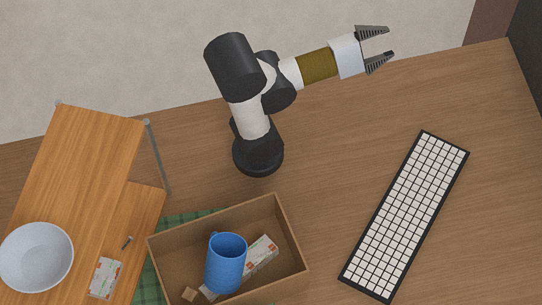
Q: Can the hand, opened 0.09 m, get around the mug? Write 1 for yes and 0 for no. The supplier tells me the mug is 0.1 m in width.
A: 0
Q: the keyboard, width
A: approximately 0.16 m
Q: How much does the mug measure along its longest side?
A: approximately 0.17 m
